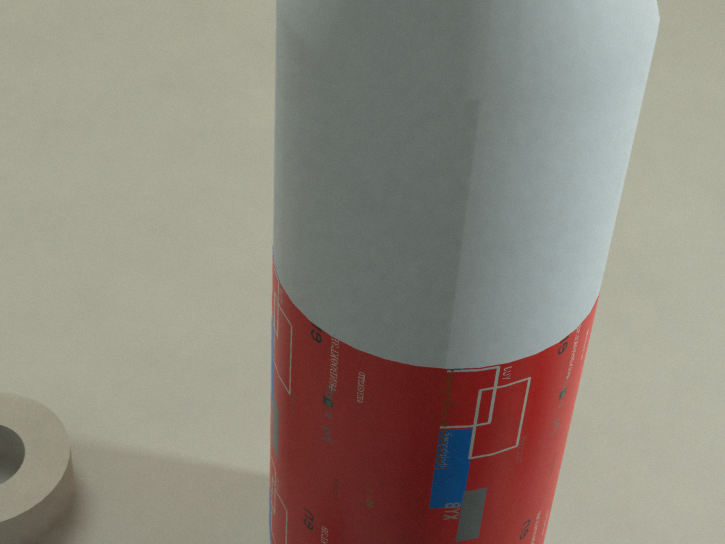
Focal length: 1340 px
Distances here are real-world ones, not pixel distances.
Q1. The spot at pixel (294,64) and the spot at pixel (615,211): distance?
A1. 3.5 inches

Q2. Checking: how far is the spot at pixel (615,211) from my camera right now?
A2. 12.9 inches

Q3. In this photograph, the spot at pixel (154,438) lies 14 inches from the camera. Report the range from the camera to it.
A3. 14 inches

